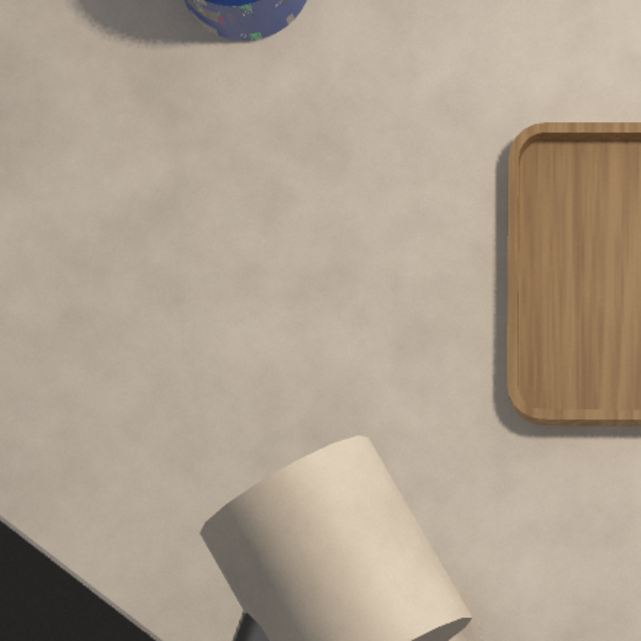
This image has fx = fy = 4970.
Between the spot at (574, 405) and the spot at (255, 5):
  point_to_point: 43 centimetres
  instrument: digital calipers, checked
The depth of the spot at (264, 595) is 355 centimetres.
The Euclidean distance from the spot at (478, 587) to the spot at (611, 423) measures 18 centimetres.
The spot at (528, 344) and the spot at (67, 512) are 41 centimetres apart.
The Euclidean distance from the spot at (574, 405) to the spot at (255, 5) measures 43 centimetres.
